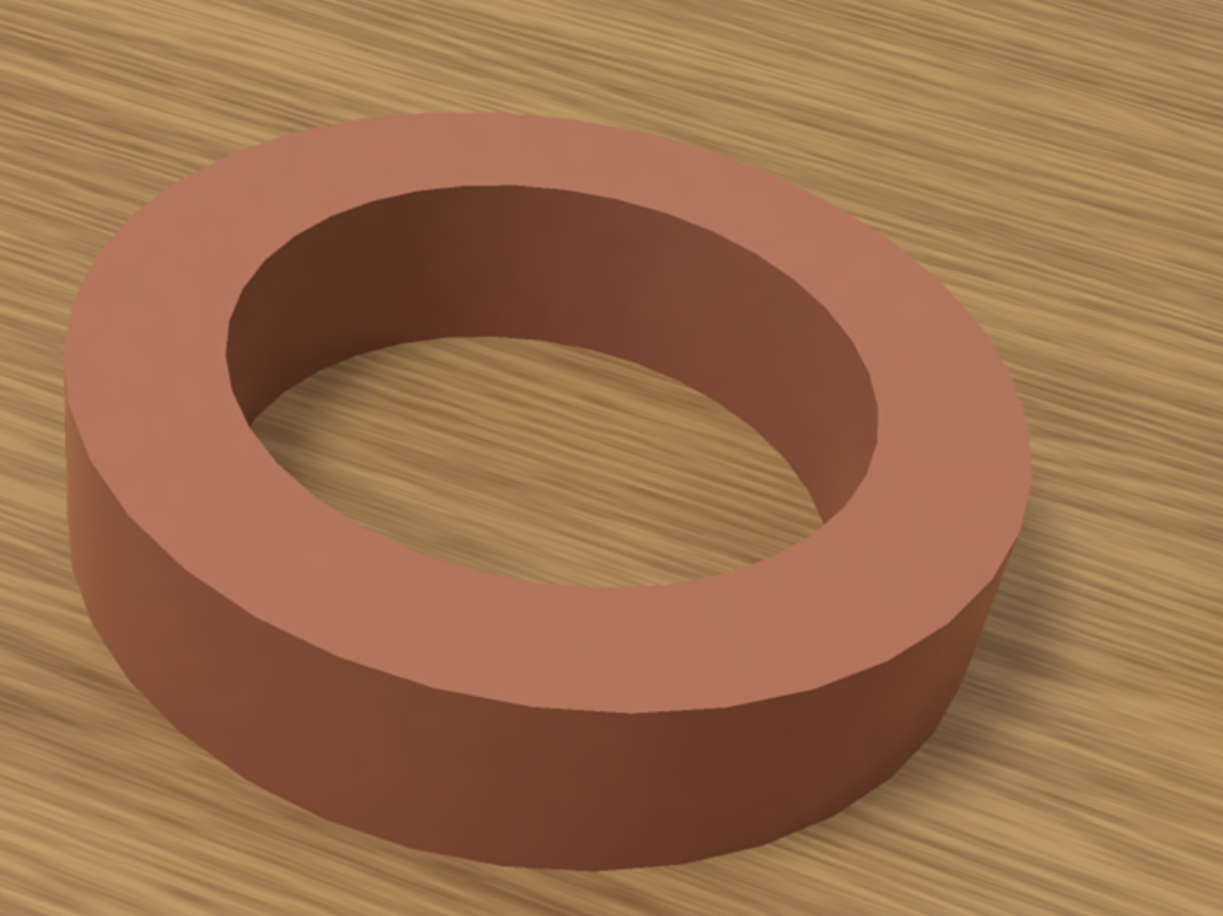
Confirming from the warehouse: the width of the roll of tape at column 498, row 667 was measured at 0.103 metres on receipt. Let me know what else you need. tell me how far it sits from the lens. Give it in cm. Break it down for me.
Real size: about 10.3 cm (from the question)
Endpoints: (64, 401), (999, 582)
Apparent size = sqrt((999 - 64)^2 + (582 - 401)^2) = 952 px
Focal length: about 2140 px
Distance = focal length * real size / apparent size = 2140 * 10.3 / 952 = 23.2 cm
